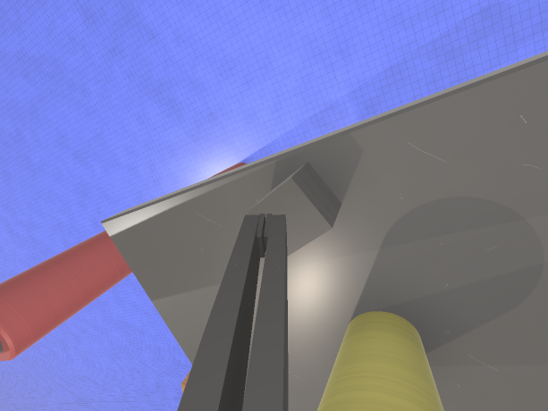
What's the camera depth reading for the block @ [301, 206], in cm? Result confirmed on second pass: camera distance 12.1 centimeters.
12.1 centimeters
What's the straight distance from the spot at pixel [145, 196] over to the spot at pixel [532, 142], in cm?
about 102.6 centimeters
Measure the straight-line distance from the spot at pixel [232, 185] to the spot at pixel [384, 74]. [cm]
about 57.1 centimeters
